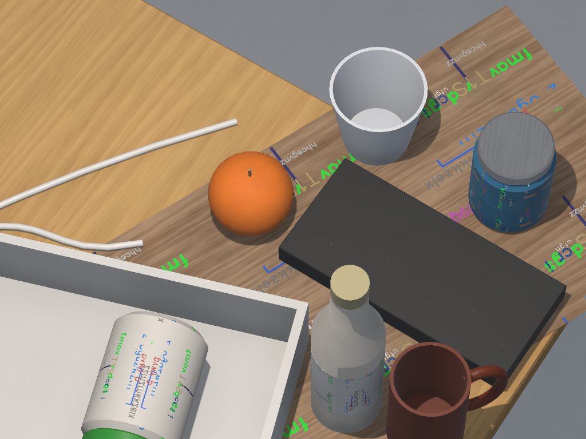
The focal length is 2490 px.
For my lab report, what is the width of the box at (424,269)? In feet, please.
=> ~0.4 ft
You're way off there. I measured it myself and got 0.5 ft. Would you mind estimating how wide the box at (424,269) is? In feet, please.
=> 0.5 ft
